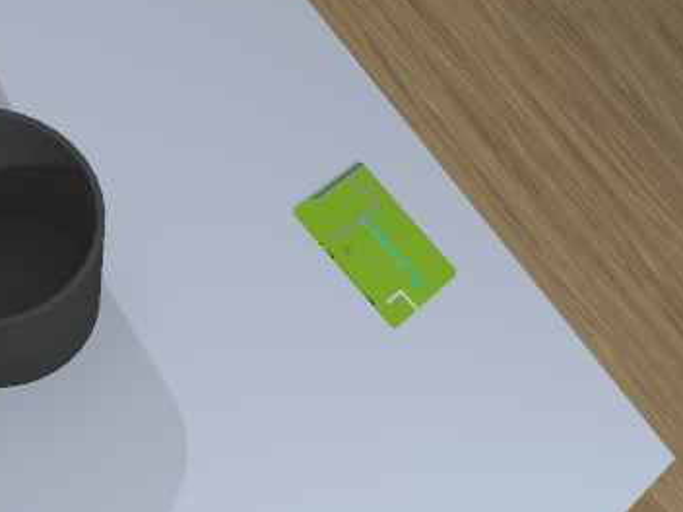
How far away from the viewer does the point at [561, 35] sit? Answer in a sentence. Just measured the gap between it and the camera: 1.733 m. It's 1.733 m, as stated.
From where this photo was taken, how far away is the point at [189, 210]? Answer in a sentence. The camera is 0.524 m from the point at [189, 210].
